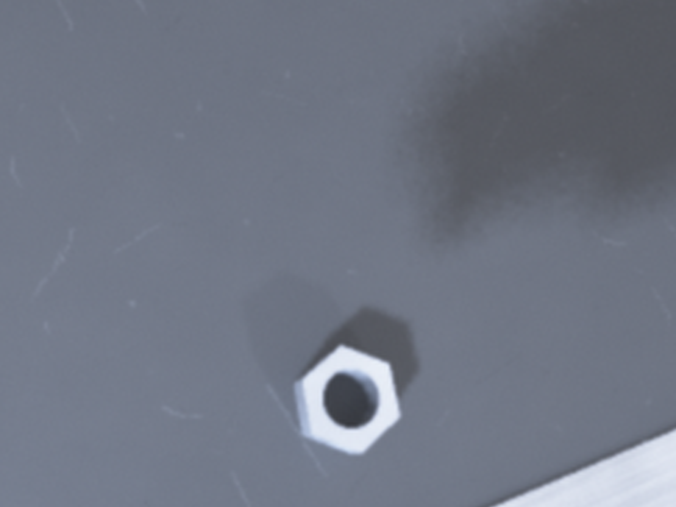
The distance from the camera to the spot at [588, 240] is 25.5 cm.
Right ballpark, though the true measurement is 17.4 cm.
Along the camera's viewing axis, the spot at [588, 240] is 17.4 cm out.
